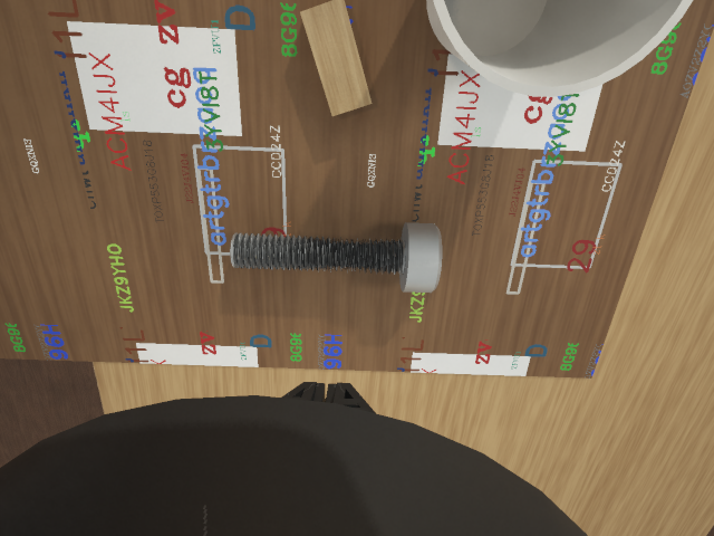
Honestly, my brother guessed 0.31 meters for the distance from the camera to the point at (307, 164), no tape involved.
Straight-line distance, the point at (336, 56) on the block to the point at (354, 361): 0.18 meters.
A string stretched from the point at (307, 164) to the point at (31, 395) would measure 1.38 meters.
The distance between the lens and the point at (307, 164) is 0.23 meters.
